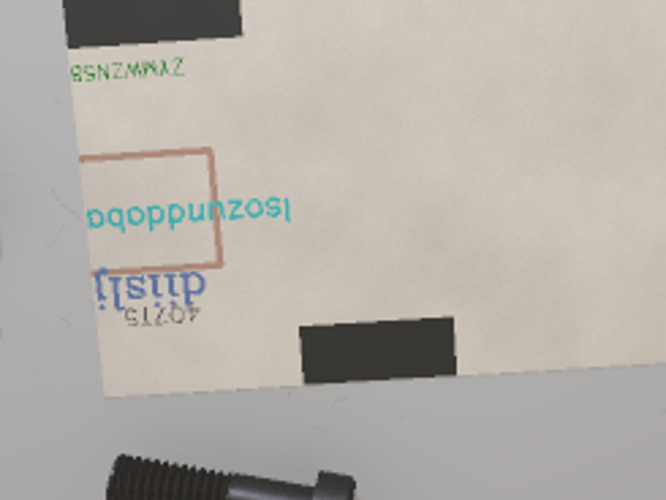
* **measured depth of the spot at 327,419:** 10 in
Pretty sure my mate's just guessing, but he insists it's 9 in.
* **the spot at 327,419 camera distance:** 10 in
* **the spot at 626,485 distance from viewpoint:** 10 in
